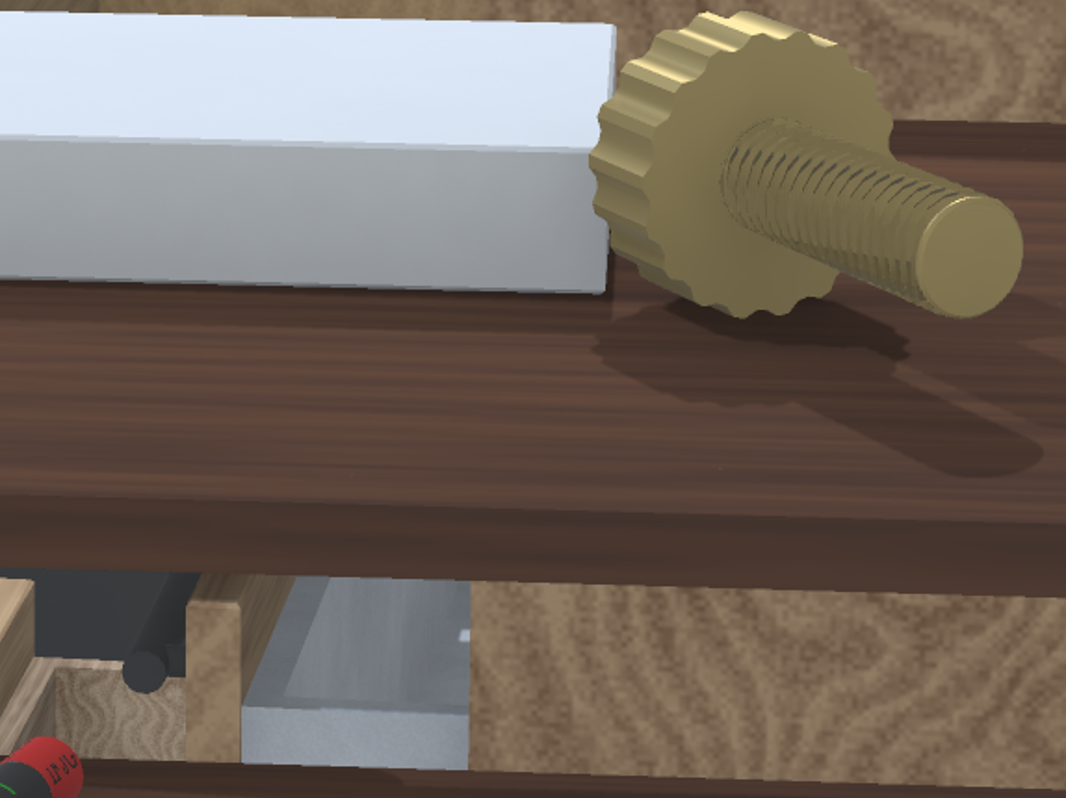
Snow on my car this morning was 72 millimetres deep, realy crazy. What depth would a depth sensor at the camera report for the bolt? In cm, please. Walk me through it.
Physical size ≈ 4.2 cm
Opposite edges: (765, 309), (855, 67)
Apparent size = √((855 - 765)² + (309 - 67)²) = 258 px
Focal length ≈ 5720 px
Depth = focal length × physical size / apparent size = 5720 × 4.2 / 258 = 93.1 cm
